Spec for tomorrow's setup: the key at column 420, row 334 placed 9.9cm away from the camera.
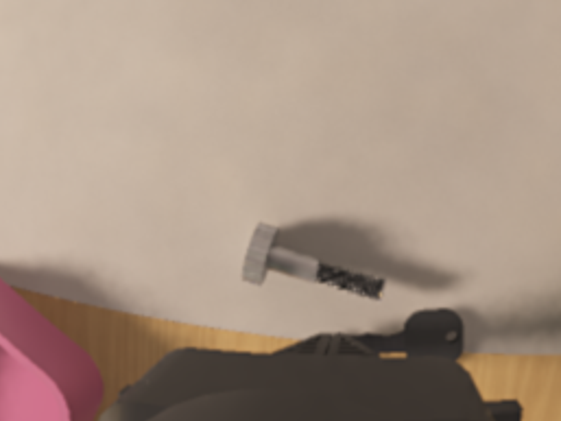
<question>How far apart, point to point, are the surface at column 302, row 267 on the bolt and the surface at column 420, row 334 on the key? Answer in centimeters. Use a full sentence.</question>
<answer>The direct distance between the surface at column 302, row 267 on the bolt and the surface at column 420, row 334 on the key works out to 4.6cm.</answer>
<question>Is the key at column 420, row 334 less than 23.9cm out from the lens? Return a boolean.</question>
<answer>True</answer>
